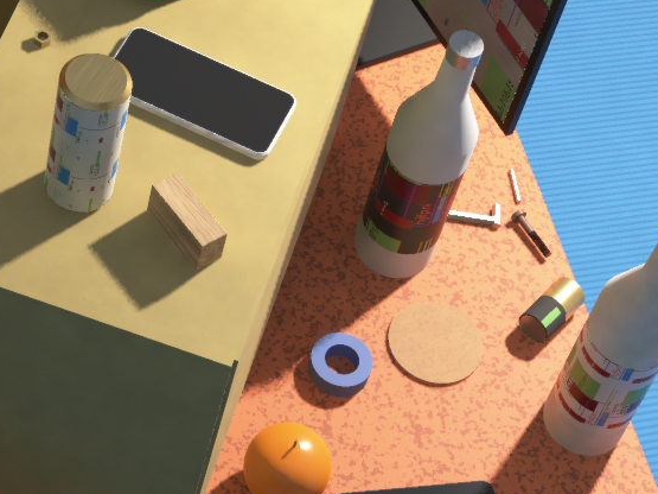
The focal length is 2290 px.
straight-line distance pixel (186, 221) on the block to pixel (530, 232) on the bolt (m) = 0.58
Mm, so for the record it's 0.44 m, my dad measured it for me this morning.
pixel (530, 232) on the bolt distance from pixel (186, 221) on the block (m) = 0.44
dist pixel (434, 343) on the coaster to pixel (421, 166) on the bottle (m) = 0.14
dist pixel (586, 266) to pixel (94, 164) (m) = 1.16
